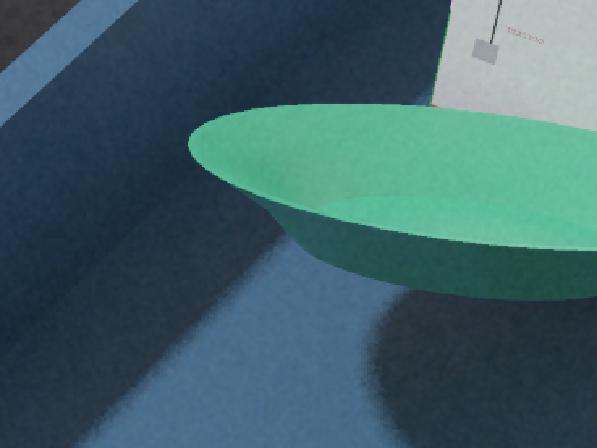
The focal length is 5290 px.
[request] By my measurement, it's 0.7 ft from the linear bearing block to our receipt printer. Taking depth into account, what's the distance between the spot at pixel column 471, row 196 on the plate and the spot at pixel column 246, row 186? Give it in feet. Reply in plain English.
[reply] About 0.3 ft apart.
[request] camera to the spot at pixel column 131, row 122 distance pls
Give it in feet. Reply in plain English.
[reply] It's 4.5 ft away.
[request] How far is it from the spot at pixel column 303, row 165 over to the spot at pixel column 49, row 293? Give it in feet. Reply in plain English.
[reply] Straight line: 0.3 ft.
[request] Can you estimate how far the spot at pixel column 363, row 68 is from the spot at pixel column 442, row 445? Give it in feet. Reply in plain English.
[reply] About 0.5 ft apart.
